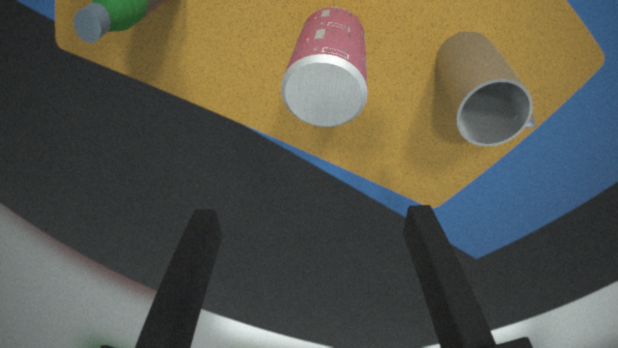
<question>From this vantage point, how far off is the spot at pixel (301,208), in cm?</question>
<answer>182.2 centimeters.</answer>
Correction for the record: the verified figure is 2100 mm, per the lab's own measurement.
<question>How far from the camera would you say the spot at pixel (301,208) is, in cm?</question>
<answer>210 centimeters.</answer>
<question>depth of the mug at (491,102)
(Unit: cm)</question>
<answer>33.5 centimeters.</answer>
